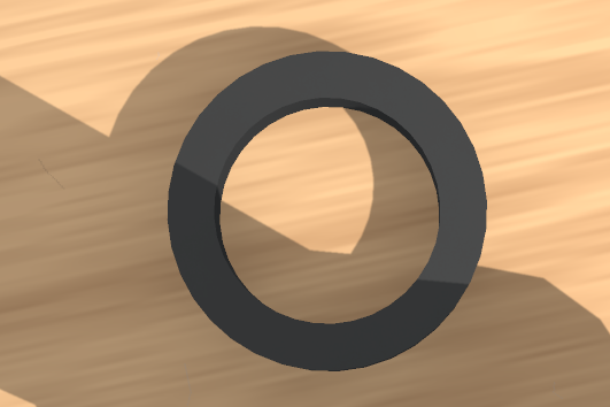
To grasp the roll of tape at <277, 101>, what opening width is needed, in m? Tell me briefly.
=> roughly 0.11 m
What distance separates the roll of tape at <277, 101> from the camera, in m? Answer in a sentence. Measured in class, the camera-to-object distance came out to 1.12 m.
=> The stated value is 1.12 m.
